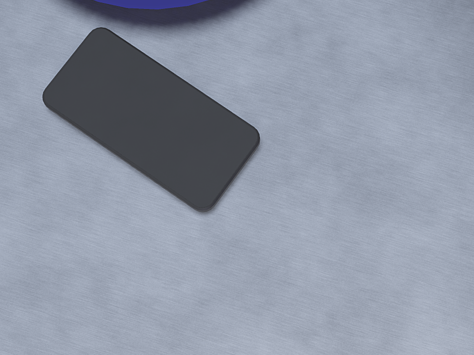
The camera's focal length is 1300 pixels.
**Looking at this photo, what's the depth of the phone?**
approx. 949 millimetres

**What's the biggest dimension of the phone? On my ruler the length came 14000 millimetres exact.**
Roughly 153 millimetres. The 14000 millimetres figure must have the wrong number or unit.

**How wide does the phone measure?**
approx. 74 millimetres

